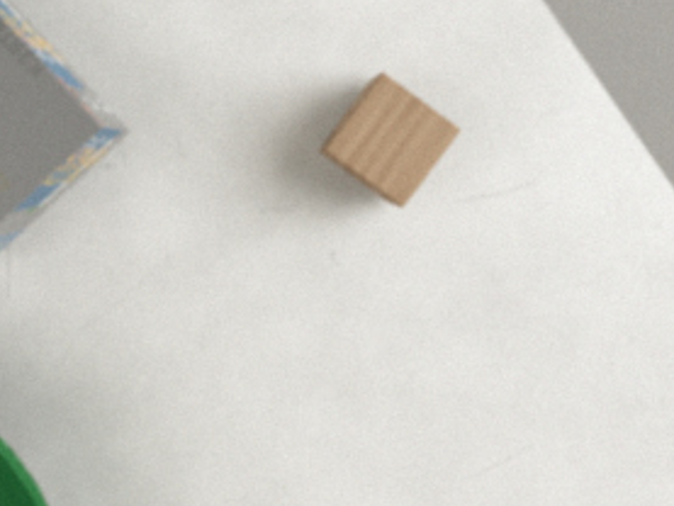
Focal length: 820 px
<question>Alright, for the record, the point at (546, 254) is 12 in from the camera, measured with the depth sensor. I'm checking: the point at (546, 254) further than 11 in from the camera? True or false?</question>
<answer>True.</answer>
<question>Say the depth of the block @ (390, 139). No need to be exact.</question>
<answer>10 in.</answer>
